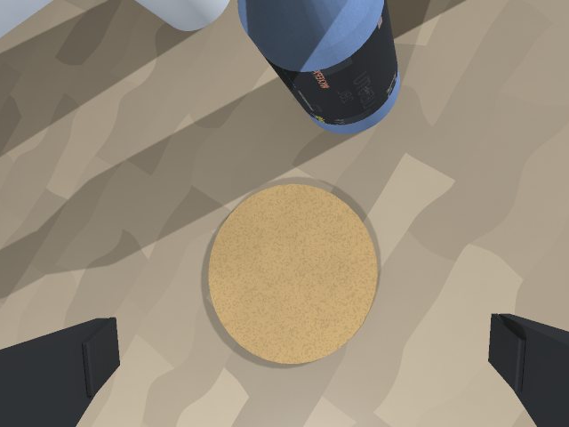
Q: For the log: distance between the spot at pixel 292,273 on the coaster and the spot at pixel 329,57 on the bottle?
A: Close to 11.8 cm.
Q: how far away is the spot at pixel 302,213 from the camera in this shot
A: Around 23.3 cm.
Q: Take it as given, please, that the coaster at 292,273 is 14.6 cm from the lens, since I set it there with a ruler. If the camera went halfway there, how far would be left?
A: That would be 7.3 cm.
